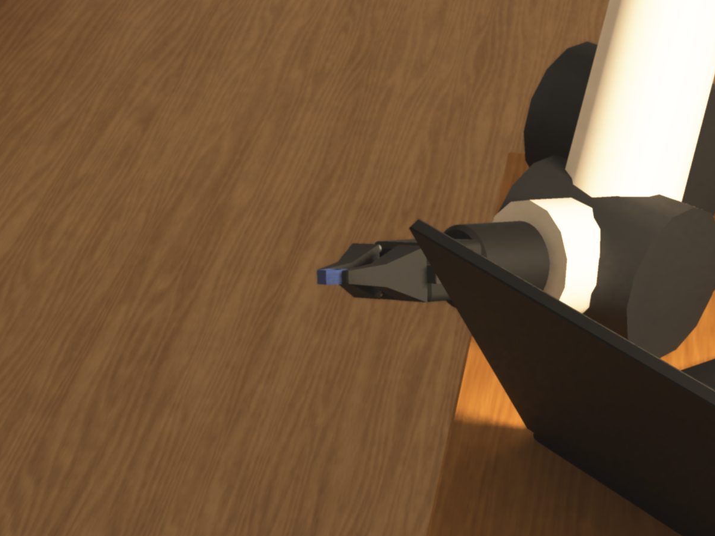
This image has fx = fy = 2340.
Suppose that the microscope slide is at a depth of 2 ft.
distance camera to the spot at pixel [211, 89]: 13.4 ft
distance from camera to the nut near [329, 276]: 4.5 ft
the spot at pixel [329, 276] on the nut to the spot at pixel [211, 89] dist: 8.9 ft
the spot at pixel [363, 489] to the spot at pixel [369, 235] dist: 2.5 ft
